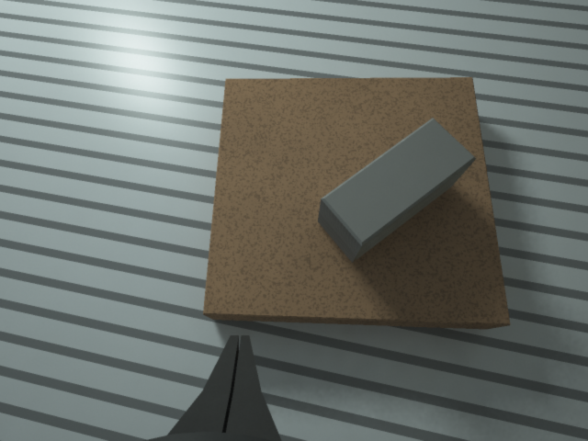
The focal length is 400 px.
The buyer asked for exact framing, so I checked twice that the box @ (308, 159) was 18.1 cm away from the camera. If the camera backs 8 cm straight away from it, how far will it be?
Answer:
26.1 cm
